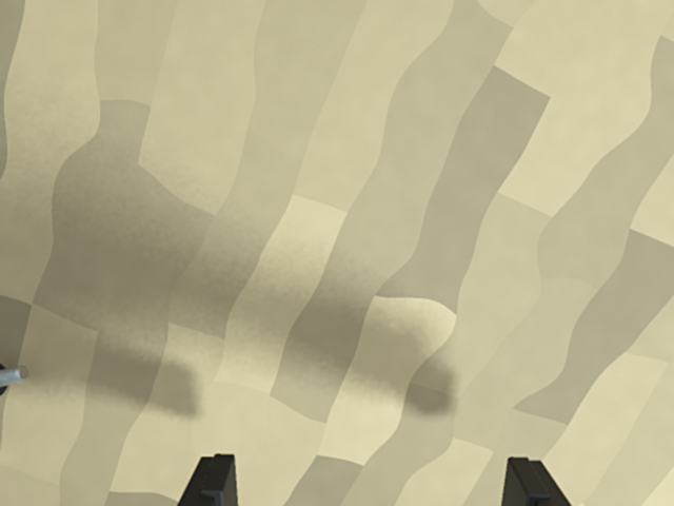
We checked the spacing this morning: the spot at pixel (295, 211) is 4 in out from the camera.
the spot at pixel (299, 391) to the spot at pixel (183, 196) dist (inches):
2
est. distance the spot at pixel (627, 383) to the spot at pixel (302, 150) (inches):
4
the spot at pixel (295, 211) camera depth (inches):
4
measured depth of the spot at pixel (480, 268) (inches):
4
